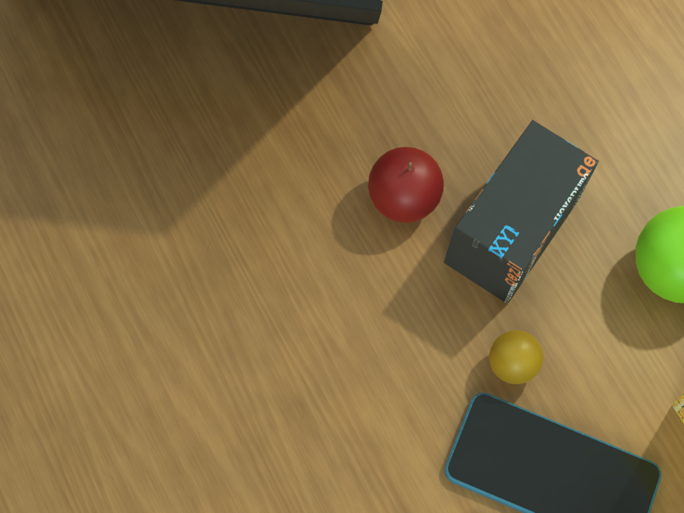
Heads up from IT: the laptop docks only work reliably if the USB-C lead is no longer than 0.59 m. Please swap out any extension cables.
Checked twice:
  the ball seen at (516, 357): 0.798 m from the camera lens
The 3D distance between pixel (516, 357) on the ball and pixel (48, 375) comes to 0.283 m.
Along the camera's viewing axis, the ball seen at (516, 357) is 0.798 m out.
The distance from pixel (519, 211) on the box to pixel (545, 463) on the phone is 0.153 m.
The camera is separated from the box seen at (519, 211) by 0.807 m.
